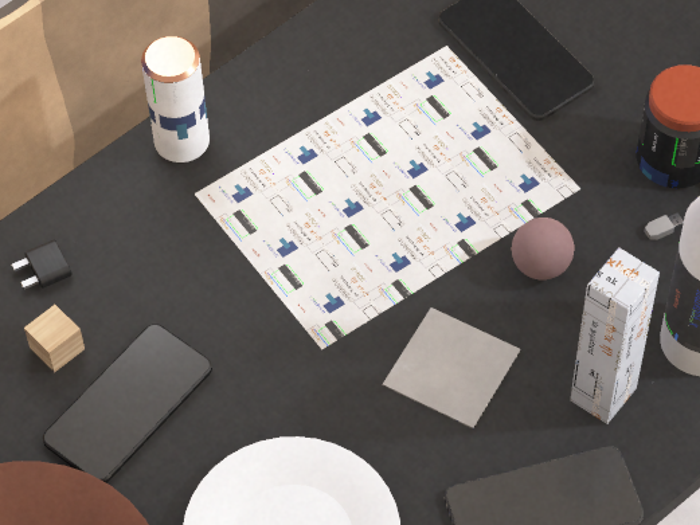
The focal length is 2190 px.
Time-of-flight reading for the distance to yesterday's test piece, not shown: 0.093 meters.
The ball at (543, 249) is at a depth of 2 meters.
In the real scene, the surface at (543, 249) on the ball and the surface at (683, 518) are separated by 0.9 meters, point to point.
